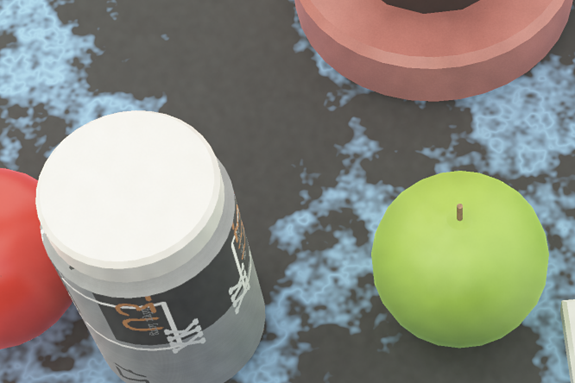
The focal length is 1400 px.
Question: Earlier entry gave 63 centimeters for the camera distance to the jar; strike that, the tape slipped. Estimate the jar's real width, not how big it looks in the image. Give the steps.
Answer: Distance from the camera ≈ 55.0 cm
Endpoints: (71, 298), (237, 208)
Size in pixels = √((237 - 71)² + (298 - 208)²) = 189 px
True size = distance from the camera × size in pixels / focal length = 55.0 × 189 / 1400 = 7.4 cm
